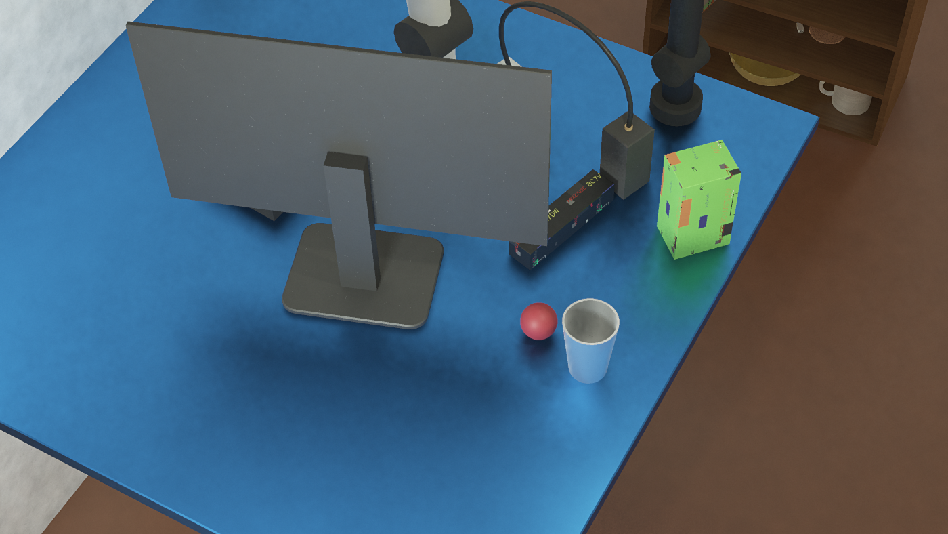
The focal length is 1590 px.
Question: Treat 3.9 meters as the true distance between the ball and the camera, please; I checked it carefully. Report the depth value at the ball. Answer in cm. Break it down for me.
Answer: Depth = 390.0 cm (from the question)
There's nothing to calculate: the depth is 390.0 cm.
